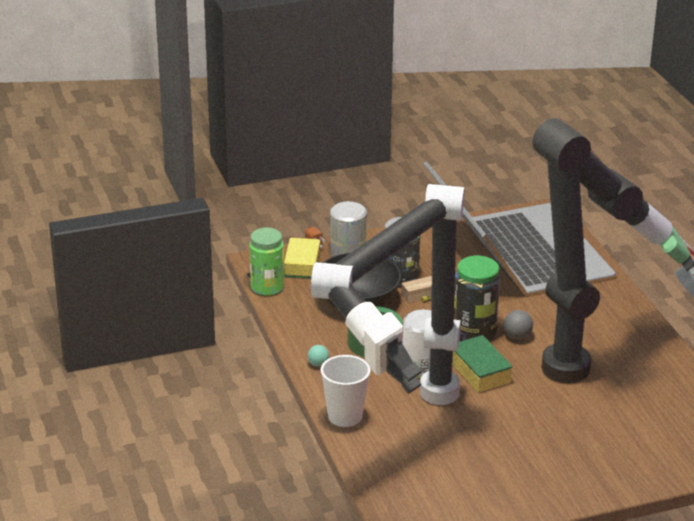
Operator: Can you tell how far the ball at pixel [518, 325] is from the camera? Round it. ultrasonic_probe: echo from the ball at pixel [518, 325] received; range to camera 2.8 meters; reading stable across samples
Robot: 2.8 meters
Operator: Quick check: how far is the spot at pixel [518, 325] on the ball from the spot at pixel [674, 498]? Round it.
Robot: approximately 0.4 meters
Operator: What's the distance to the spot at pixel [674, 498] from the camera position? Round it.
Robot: approximately 2.5 meters
